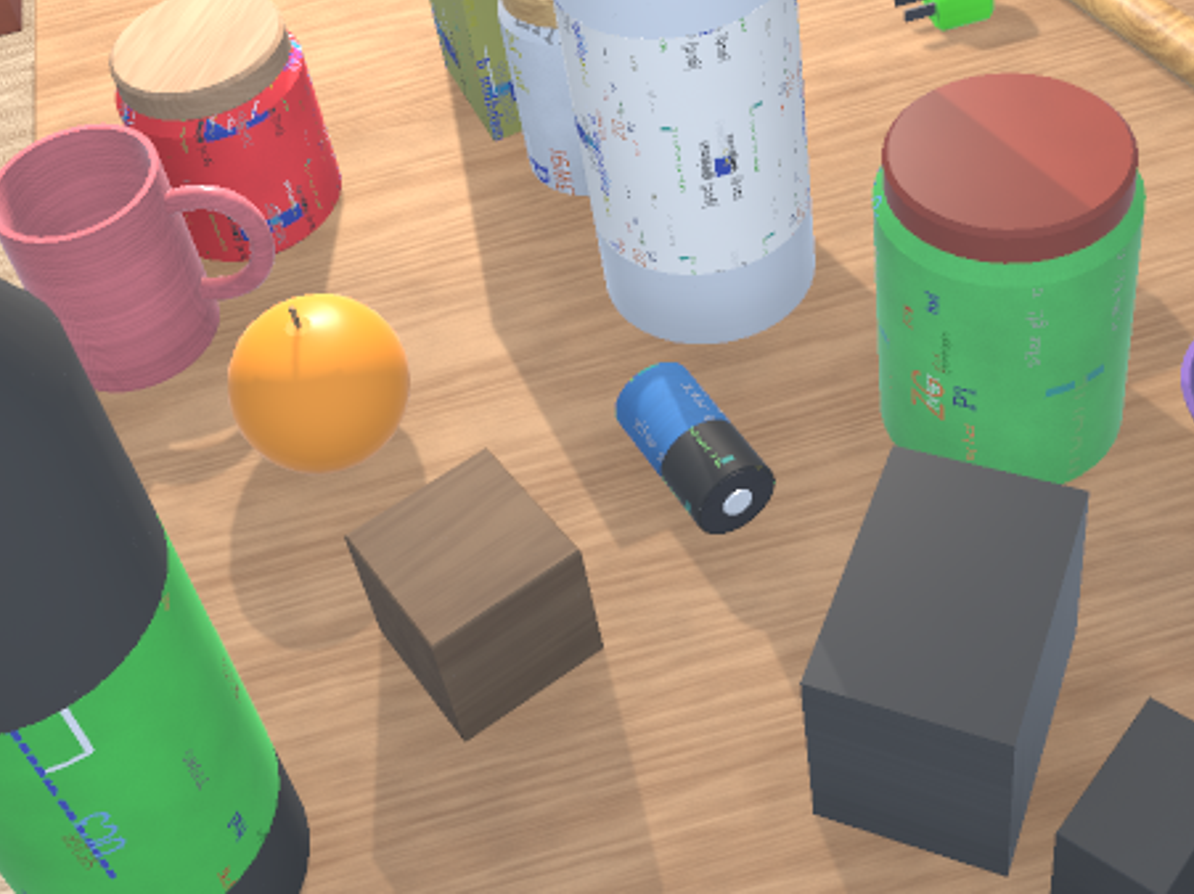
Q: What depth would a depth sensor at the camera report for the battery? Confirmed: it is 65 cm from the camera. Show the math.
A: Distance ≈ 65.0 cm (given)
There's nothing to calculate: the depth is 65.0 cm.
